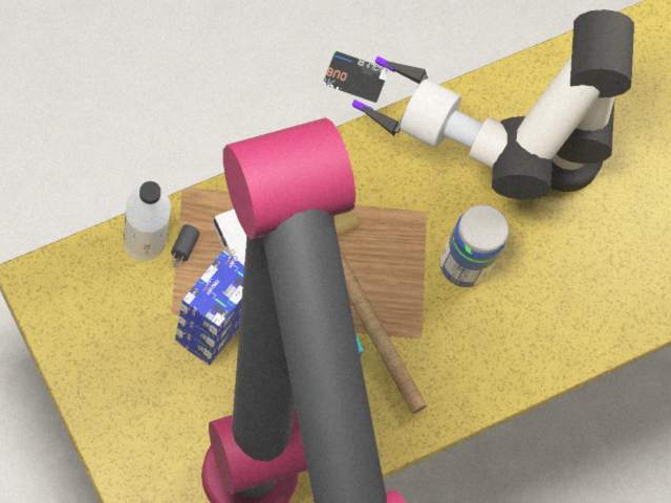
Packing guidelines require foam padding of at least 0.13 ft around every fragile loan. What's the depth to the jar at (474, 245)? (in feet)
about 9.2 ft
